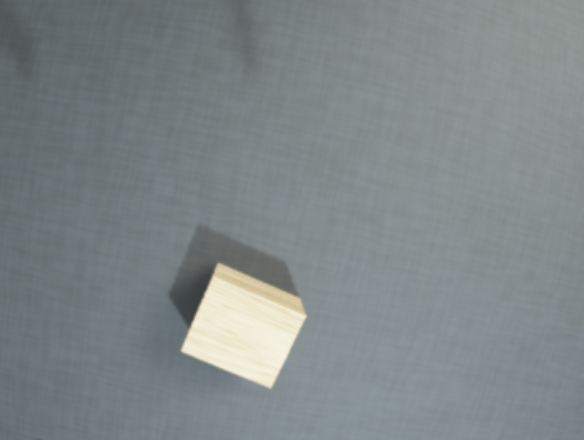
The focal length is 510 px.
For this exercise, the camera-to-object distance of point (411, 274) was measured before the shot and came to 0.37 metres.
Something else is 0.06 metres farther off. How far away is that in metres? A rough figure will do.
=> It works out to 0.43 metres.
